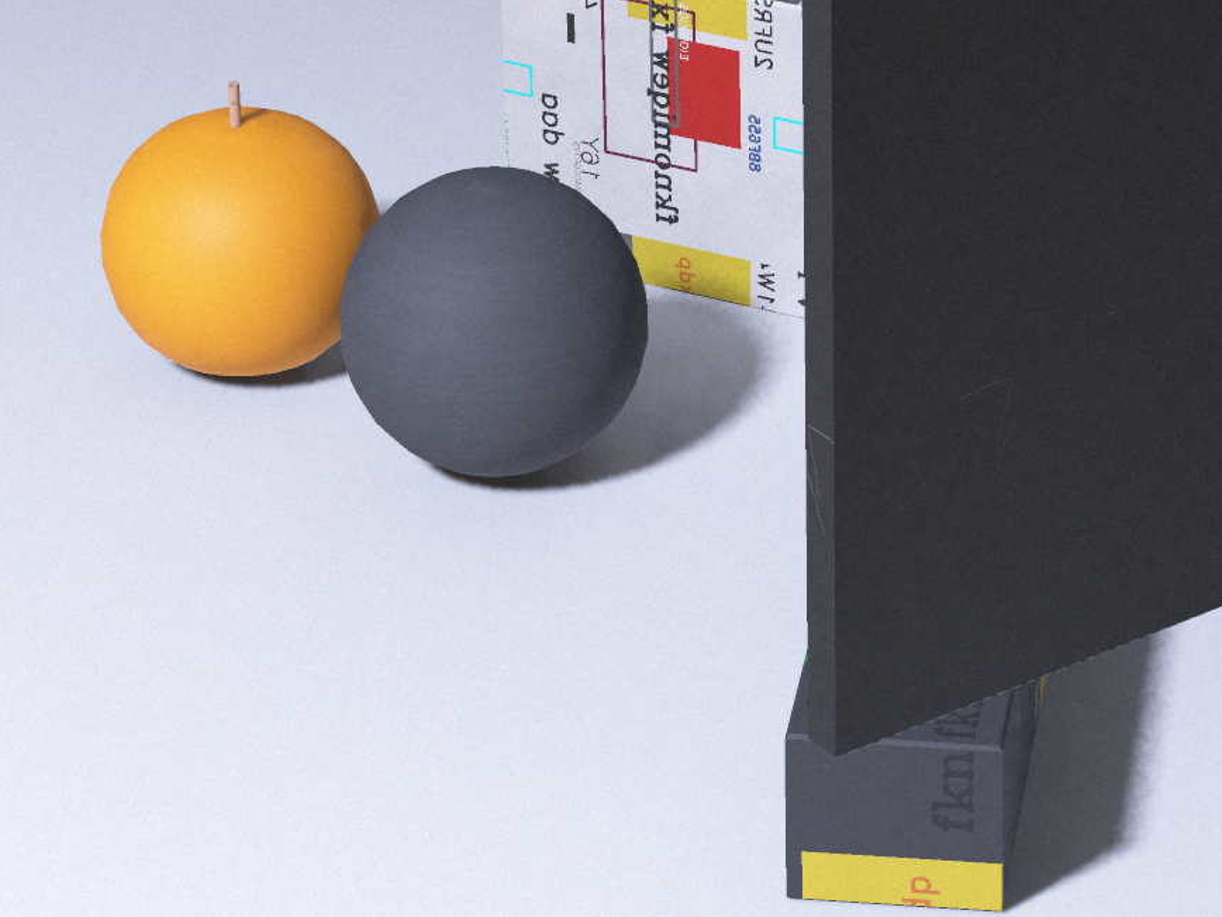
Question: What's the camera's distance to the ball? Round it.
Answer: Approx. 1.4m

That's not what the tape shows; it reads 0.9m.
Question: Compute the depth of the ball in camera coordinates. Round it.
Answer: 0.9m

